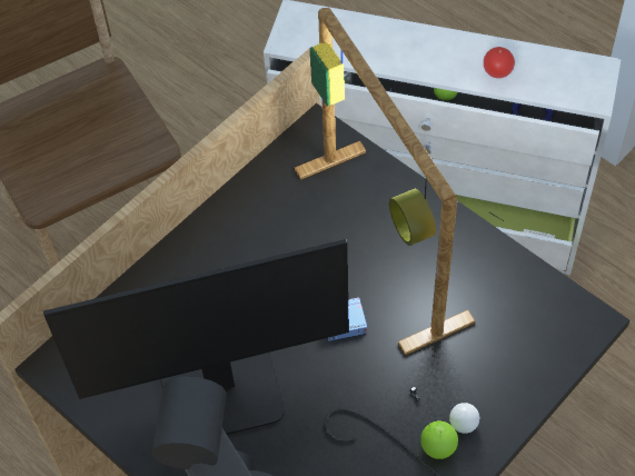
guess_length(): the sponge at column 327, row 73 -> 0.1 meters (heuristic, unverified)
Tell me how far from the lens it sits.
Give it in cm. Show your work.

Real size ≈ 12.1 cm
Edges: (325, 43), (329, 104)
Size in the image = sqrt((329 - 325)^2 + (104 - 43)^2) = 61 px
Focal length ≈ 1280 px
Depth = focal length * real size / size in the image = 1280 * 12.1 / 61 = 253.9 cm
